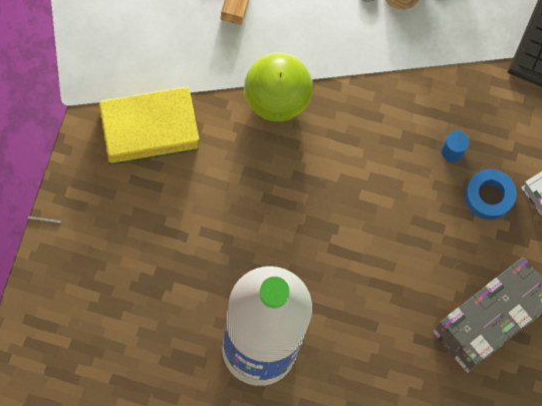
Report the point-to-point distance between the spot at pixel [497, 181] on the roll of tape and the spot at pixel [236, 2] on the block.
That's roughly 0.39m.

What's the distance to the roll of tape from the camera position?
The roll of tape sits about 1.96m away.

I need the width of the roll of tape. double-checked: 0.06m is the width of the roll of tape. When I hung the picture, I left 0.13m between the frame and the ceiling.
According to the information above, 0.06m.

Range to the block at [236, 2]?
The depth is 2.06m.

